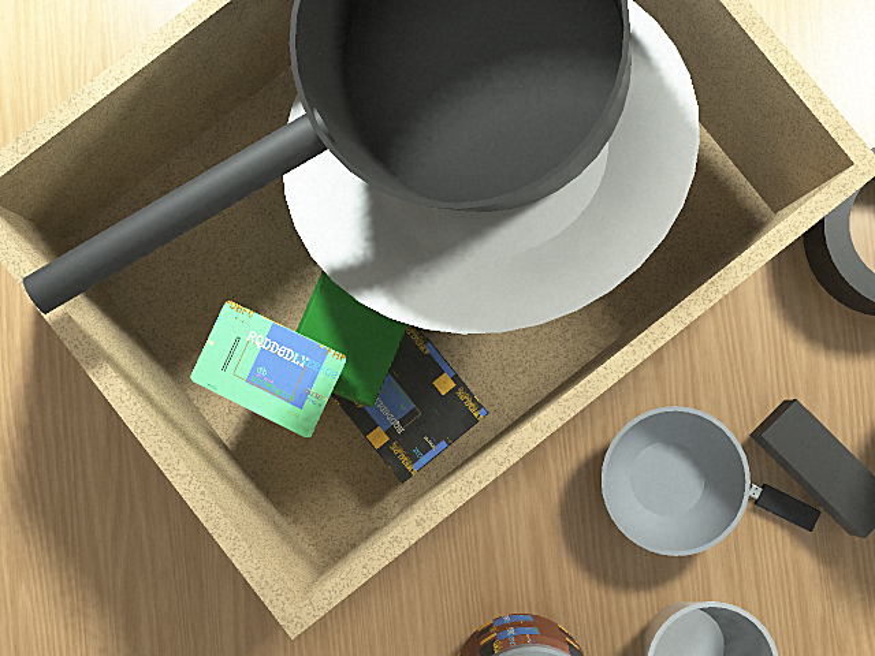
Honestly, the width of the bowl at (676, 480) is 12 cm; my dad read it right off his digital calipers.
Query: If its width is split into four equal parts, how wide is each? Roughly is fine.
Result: 3 cm
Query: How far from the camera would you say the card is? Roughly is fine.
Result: 102 cm
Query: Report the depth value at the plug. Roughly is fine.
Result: 109 cm
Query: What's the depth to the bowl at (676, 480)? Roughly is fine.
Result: 110 cm
